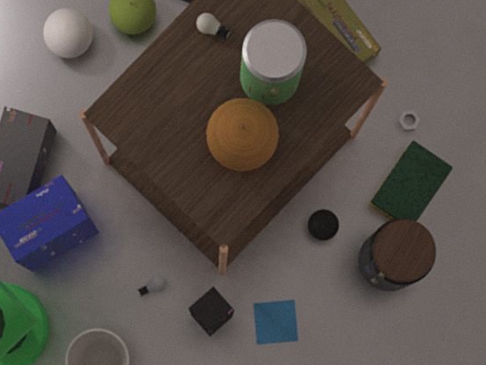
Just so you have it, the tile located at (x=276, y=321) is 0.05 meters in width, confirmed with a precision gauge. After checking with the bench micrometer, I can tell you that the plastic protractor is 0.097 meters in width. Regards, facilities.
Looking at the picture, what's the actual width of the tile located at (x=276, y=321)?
0.05 meters
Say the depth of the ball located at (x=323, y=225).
1.53 meters
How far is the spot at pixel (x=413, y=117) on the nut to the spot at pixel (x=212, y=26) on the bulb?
0.39 meters
